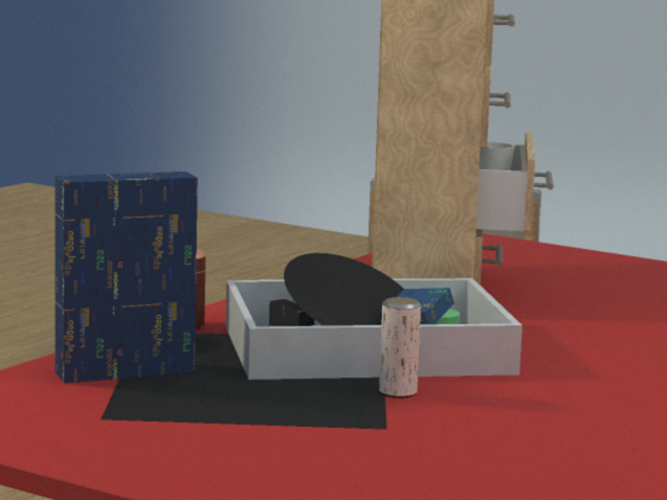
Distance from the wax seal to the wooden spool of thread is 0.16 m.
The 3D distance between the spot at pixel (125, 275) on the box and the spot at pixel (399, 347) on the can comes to 0.4 m.
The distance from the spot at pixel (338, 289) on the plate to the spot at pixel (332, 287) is 0.01 m.
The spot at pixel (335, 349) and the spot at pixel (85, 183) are 0.43 m apart.
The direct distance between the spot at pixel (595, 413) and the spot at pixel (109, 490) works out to 0.72 m.
